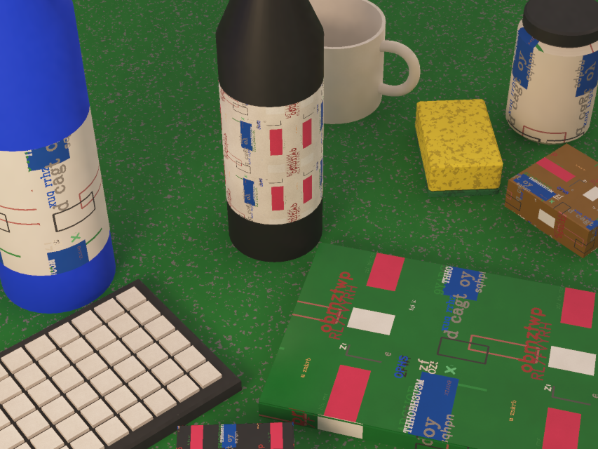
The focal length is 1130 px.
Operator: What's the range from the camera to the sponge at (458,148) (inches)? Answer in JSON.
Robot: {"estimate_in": 37}
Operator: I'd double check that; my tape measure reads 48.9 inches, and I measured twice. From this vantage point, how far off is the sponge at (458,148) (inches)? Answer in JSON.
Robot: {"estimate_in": 48.9}
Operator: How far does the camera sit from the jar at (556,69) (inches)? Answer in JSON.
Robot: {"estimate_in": 48.9}
